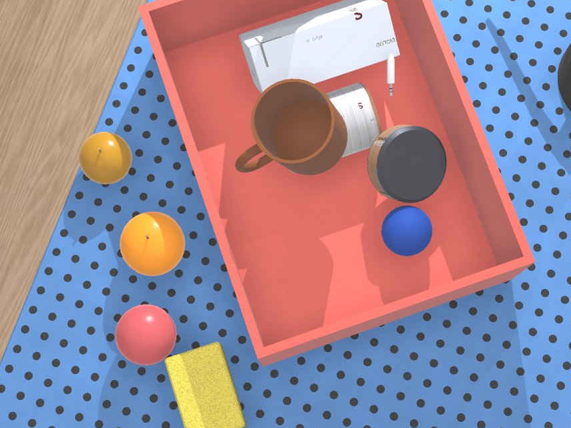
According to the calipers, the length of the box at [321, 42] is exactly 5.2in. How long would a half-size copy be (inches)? 2.6in
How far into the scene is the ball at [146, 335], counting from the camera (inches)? About 33.4in
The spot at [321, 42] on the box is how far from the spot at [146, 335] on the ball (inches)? About 11.7in
